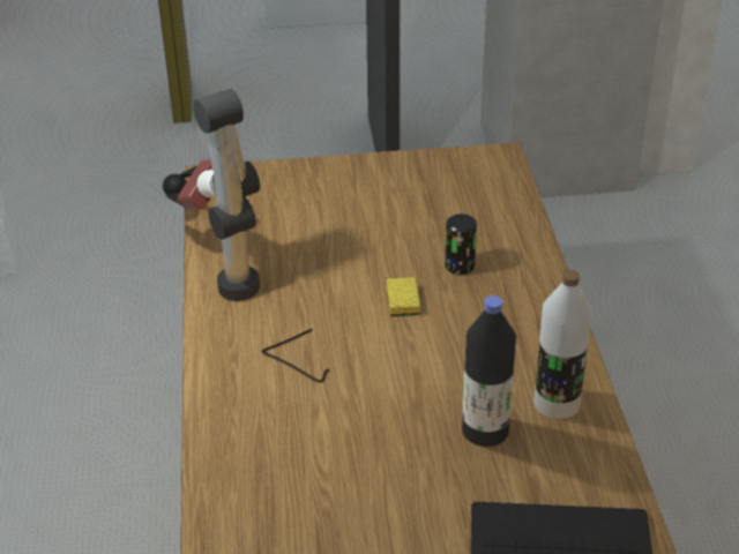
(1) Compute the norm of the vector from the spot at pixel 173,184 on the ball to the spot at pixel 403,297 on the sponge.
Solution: 0.59 meters or so.
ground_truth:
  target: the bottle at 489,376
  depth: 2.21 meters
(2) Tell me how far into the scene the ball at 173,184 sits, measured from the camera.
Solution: 2.79 meters from the camera.
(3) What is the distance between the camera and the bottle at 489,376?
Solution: The camera is 2.21 meters from the bottle at 489,376.
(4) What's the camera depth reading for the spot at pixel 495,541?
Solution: The camera is 2.13 meters from the spot at pixel 495,541.
